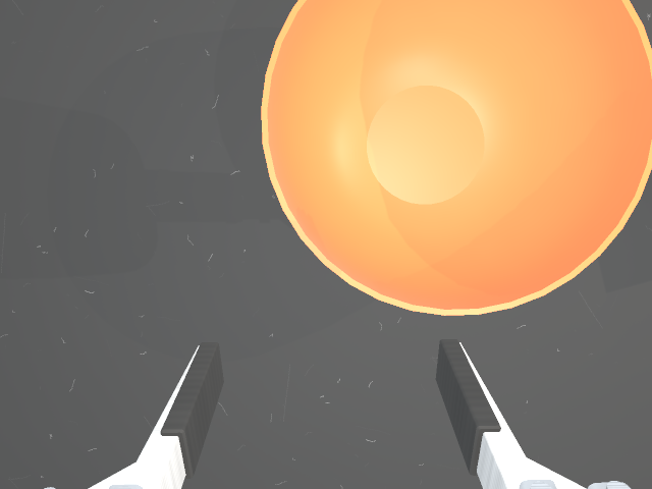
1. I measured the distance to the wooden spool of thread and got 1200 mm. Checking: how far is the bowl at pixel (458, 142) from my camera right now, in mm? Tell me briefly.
About 276 mm from the camera.
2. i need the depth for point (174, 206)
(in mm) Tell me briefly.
Estimated at 286 mm.
